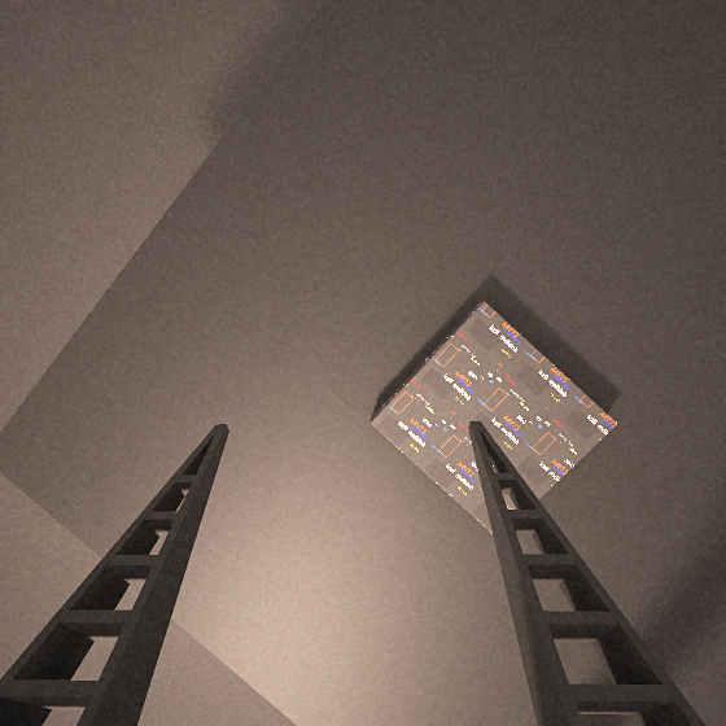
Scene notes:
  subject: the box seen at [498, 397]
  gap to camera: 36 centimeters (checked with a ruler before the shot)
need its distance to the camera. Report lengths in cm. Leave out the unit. 36
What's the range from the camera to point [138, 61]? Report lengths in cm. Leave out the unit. 108
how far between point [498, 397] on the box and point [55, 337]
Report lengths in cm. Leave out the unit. 140
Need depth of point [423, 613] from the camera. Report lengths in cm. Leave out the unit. 41
